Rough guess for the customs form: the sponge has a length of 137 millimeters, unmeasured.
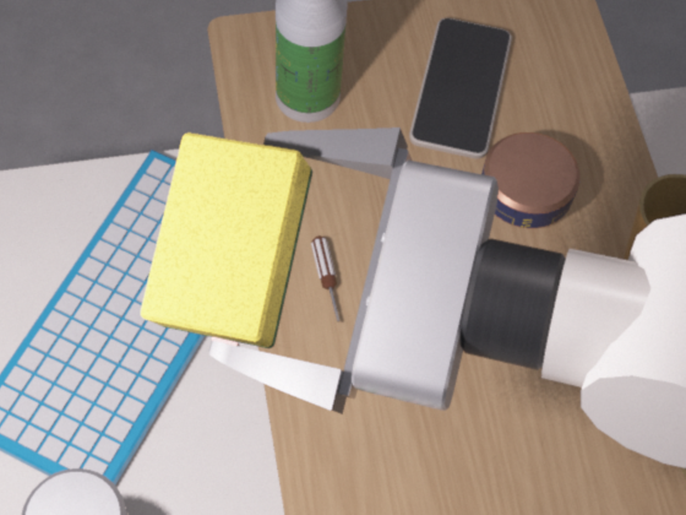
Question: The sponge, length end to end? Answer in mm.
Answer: 106 millimeters

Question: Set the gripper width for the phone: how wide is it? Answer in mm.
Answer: 72 millimeters

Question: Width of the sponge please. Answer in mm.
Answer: 73 millimeters

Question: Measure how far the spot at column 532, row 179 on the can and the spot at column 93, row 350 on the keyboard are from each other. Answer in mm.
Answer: 407 millimeters

